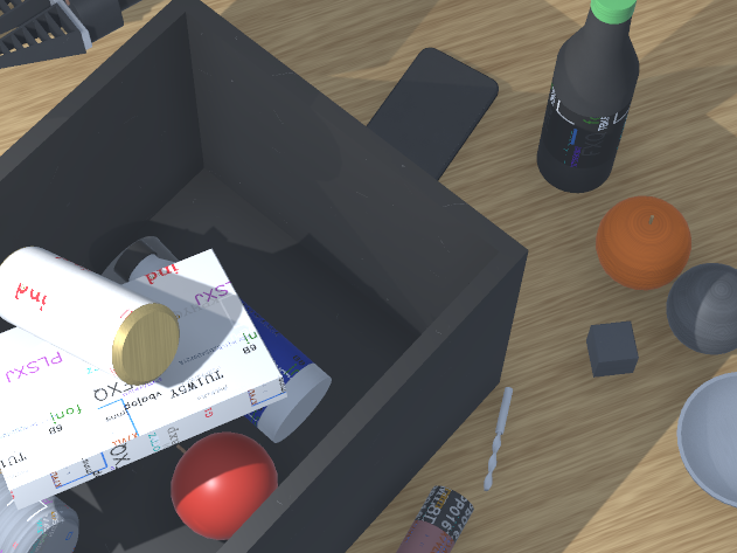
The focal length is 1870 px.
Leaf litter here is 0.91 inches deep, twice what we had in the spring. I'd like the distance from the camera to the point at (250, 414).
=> roughly 49.8 inches
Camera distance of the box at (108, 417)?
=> roughly 46.2 inches
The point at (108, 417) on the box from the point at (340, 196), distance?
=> roughly 9.6 inches
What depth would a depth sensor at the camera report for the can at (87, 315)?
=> roughly 45.1 inches
